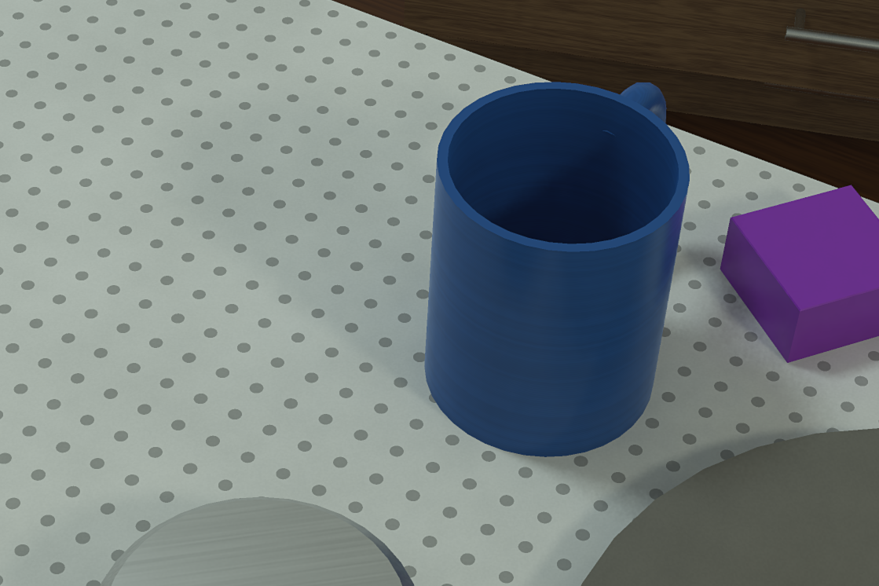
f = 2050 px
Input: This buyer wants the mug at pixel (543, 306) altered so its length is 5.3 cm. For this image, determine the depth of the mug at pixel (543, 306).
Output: About 55.4 cm.
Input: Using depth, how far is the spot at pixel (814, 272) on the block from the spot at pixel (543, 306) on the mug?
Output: About 11.1 cm.
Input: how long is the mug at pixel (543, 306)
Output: About 10.9 cm.
